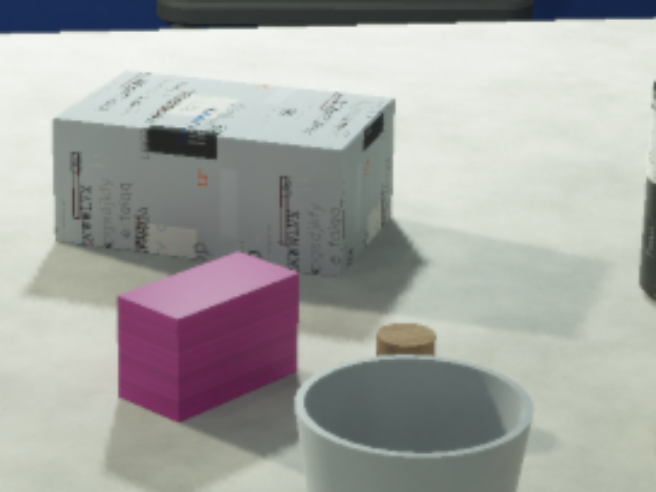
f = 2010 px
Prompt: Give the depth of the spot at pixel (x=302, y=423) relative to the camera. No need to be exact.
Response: 67 centimetres

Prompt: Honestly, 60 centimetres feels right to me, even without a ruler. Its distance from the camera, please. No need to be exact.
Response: 67 centimetres

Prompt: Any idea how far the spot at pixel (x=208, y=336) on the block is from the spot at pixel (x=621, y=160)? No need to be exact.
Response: 42 centimetres

